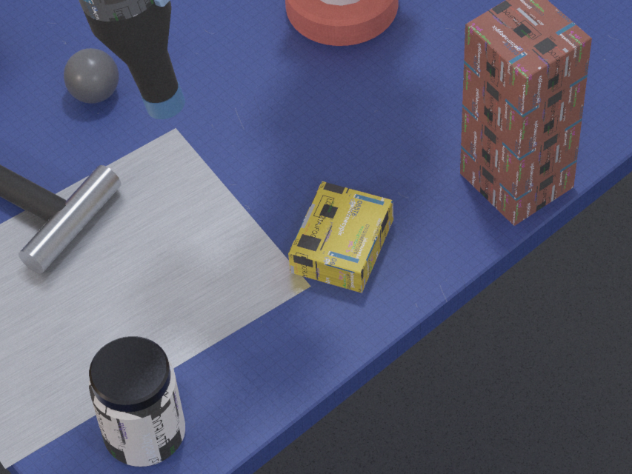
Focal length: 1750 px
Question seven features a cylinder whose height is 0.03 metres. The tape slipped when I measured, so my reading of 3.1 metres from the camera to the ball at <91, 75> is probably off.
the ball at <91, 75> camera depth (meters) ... 1.58
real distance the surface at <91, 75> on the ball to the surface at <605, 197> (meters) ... 0.96
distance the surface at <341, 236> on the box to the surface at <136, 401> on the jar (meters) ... 0.26
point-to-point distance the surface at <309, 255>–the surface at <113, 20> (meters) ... 0.34
